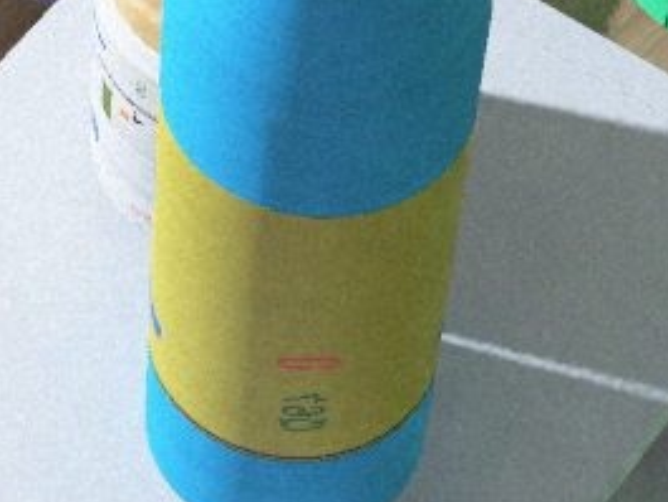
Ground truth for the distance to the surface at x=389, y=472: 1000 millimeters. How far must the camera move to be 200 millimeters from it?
That comes to 800 millimeters.

